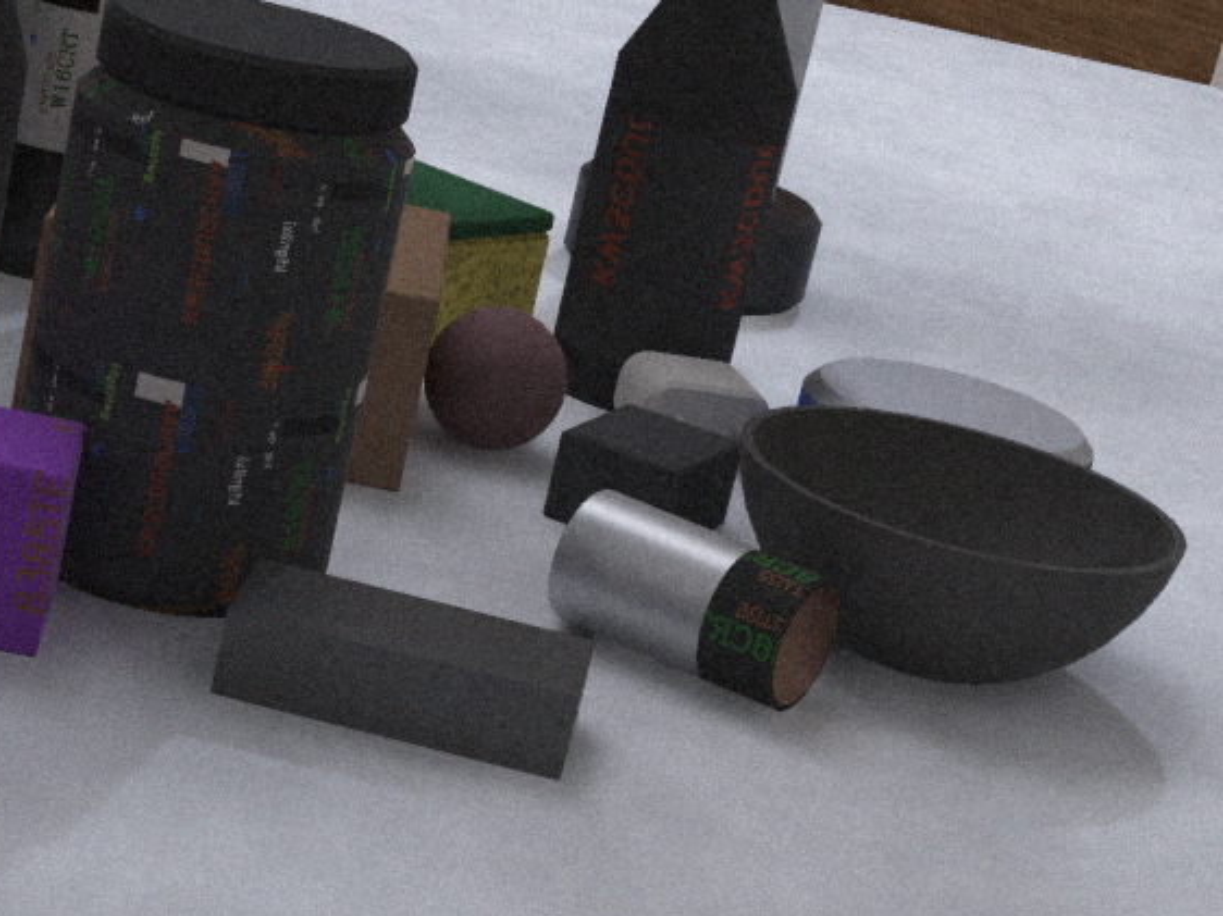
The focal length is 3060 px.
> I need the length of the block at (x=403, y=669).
7.6 cm
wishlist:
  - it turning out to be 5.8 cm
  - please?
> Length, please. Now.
7.6 cm
